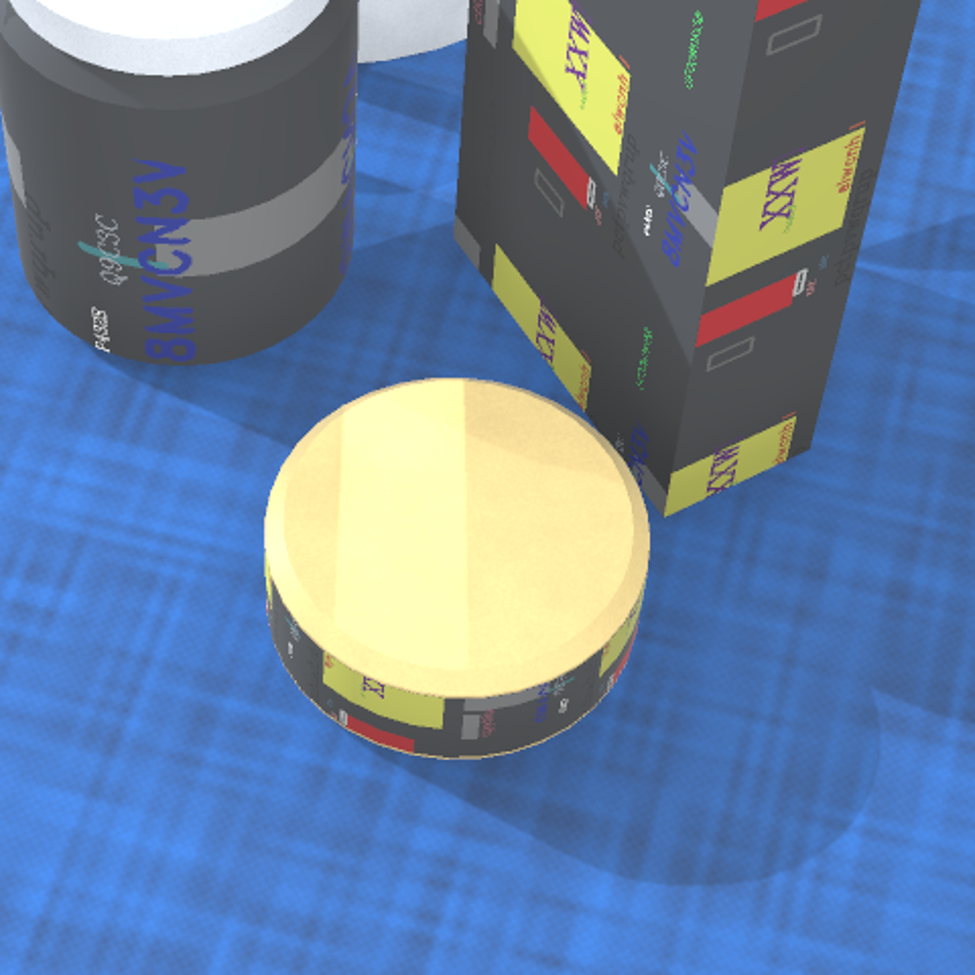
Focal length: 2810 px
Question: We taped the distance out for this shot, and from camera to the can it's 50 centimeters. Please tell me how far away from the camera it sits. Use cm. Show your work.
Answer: Depth = 50.0 cm, as given
So the depth is 50.0 cm.
